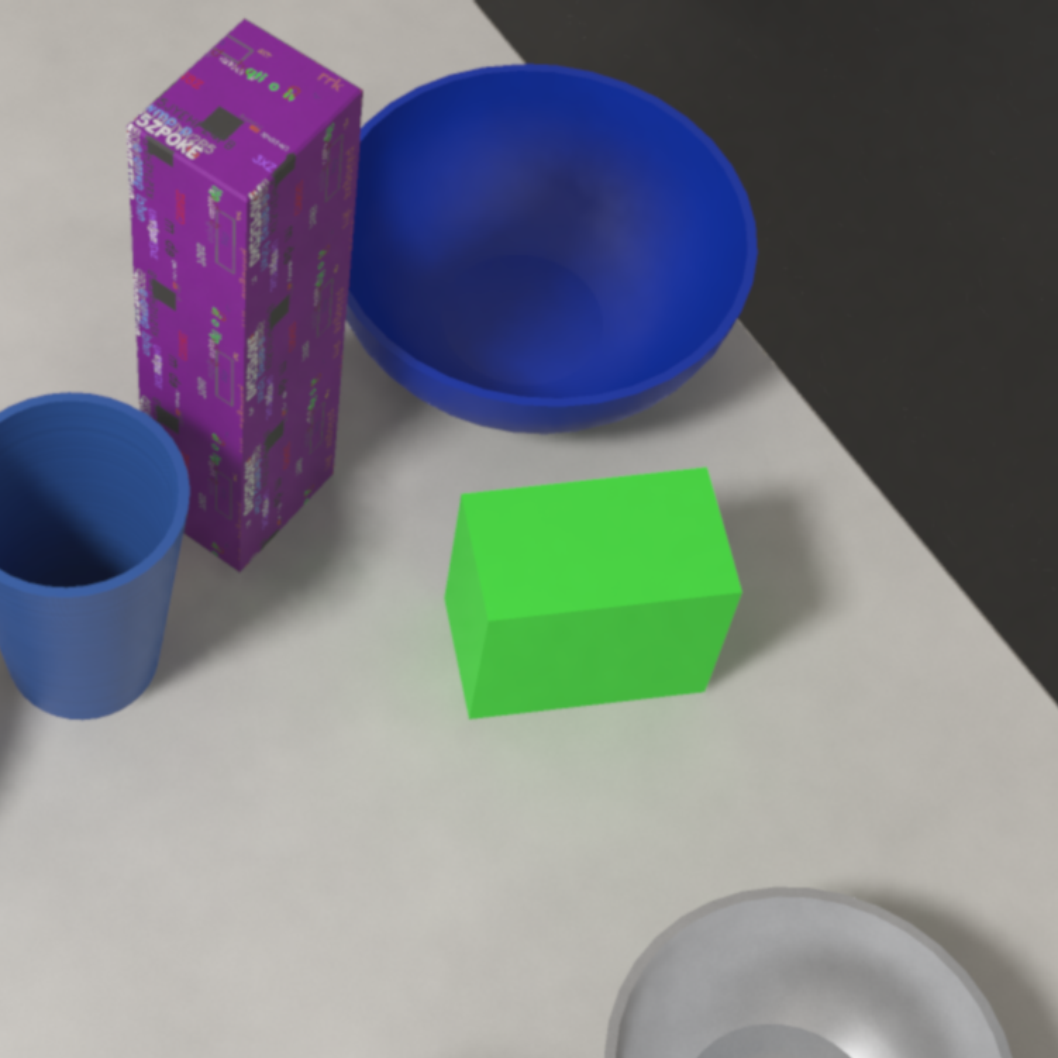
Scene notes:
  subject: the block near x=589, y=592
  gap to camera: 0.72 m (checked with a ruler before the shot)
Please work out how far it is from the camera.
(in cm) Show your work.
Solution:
Depth ~ 72.0 cm, as given
No estimate is needed, so the answer is 72.0 cm.
